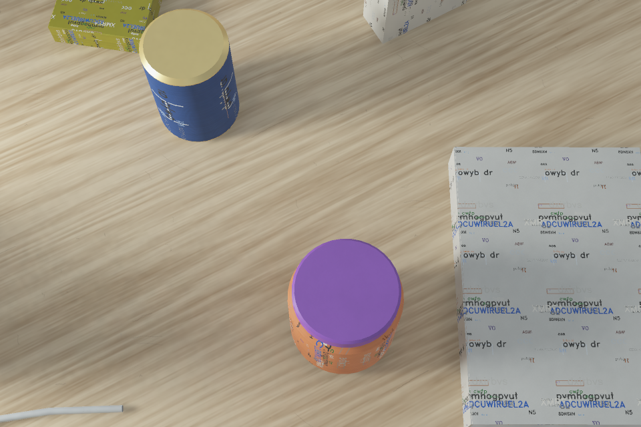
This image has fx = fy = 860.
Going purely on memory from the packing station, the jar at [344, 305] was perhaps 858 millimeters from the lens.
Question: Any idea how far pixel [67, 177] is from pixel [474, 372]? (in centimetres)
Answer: Straight line: 39.8 centimeters.

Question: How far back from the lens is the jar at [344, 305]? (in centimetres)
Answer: Close to 63.1 centimeters.

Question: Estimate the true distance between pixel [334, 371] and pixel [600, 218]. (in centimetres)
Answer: Estimated: 25.9 centimeters.

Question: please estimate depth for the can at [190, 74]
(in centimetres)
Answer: The depth is 69.1 centimeters.

